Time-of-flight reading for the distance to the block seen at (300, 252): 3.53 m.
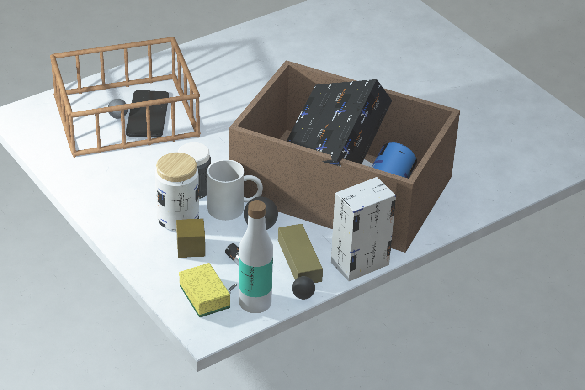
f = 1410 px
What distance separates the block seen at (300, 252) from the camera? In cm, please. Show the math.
Distance from the camera: about 353.0 cm (from the question)
There's nothing to calculate: the depth is 353.0 cm.
